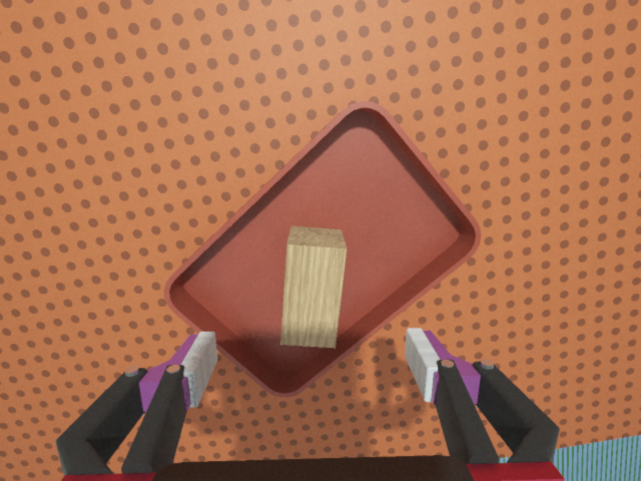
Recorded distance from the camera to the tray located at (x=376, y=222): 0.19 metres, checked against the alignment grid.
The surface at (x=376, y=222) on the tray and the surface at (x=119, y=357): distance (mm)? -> 172 millimeters
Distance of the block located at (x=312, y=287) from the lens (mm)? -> 163 millimeters
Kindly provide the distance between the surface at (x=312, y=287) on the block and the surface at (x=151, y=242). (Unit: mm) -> 95 millimeters
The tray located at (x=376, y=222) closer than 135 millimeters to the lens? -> no
